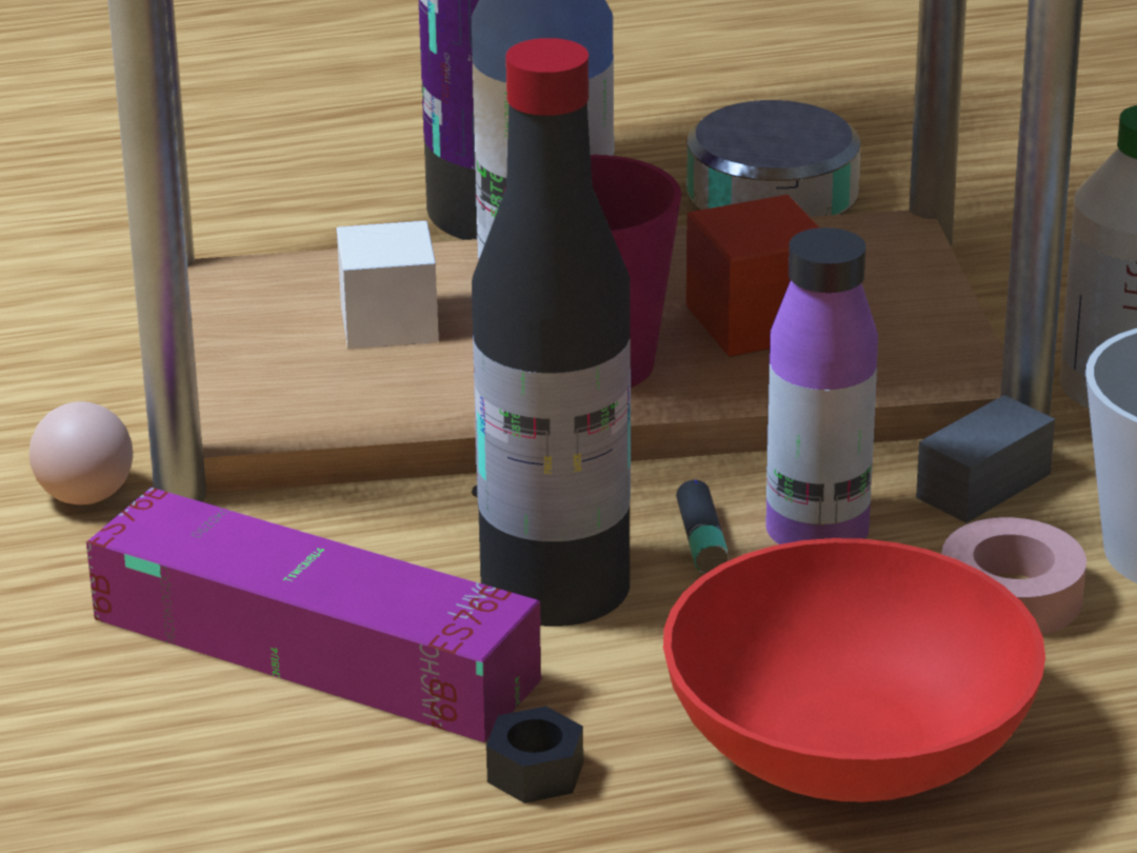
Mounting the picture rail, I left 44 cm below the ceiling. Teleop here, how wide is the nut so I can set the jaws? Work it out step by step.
Distance: about 110.5 cm
Opposite edges: (486, 754), (582, 754)
Size in pixels = 582 - 486 = 96 px
Focal length: about 3060 px
Actual size = distance * size in pixels / focal length = 110.5 * 96 / 3060 = 3.5 cm
